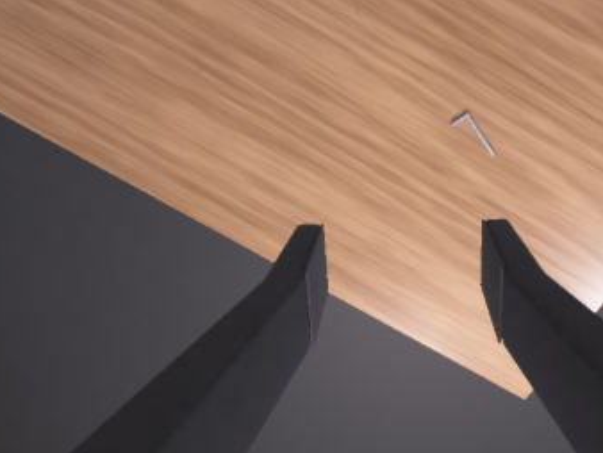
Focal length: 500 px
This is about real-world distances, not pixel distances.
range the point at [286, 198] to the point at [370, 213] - 7 cm
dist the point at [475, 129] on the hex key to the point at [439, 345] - 20 cm
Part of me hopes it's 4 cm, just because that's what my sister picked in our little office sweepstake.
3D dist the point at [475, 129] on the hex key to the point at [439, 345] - 20 cm
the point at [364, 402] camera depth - 144 cm
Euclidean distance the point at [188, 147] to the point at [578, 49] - 33 cm
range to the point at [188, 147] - 45 cm
